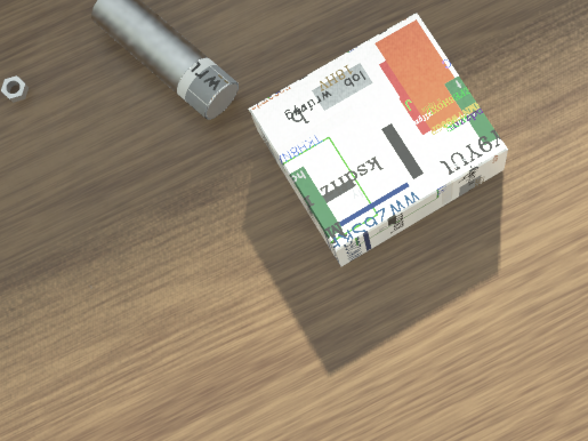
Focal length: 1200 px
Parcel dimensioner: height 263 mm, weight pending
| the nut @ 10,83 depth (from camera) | 549 mm. |
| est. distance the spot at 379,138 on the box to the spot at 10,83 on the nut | 171 mm. |
